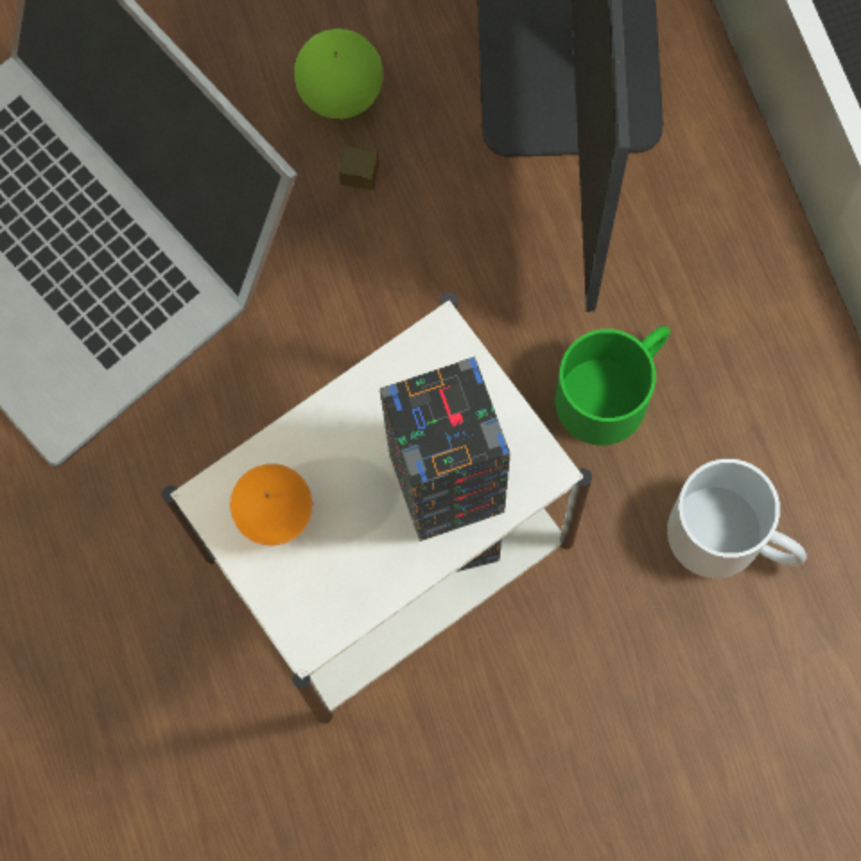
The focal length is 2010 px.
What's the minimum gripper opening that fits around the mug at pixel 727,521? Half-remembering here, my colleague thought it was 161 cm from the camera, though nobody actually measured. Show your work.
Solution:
Distance from the camera ≈ 172.5 cm
Edges: (668, 527), (779, 508)
Apparent span = √((779 - 668)² + (527 - 508)²) = 113 px
Physical span = distance from the camera × apparent span / focal length = 172.5 × 113 / 2010 = 9.7 cm
